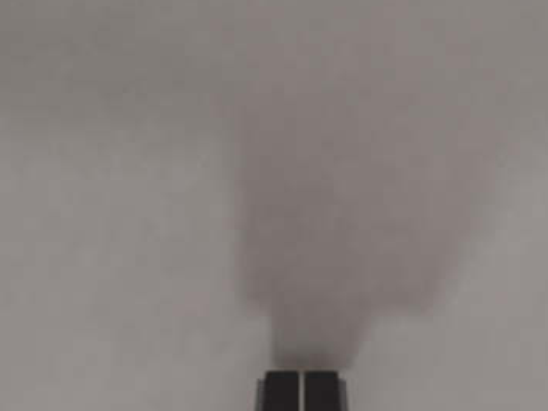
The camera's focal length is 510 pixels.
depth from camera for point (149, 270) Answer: 121 millimetres
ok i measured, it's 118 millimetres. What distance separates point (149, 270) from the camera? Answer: 118 millimetres
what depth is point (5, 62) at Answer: 96 millimetres
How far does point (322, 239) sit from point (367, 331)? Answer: 29 millimetres
